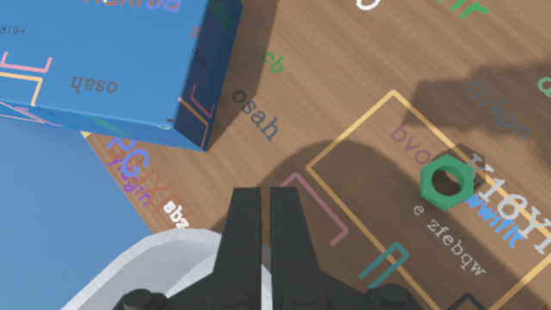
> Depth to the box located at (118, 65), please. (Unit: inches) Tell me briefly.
Depth: 7.3 in.
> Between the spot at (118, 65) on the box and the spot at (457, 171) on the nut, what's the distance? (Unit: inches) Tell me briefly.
Approximately 5.9 in.
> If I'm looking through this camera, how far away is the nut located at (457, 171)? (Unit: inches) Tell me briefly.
About 7 in.
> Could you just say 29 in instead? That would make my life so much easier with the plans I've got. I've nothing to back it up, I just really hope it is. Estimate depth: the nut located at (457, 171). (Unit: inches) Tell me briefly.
Depth: 7 in.
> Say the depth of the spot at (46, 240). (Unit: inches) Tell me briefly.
8.5 in, roughly.
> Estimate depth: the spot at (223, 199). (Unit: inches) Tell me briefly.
8 in or so.
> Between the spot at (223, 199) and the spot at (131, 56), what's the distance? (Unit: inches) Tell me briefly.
About 3 in, straight-line.
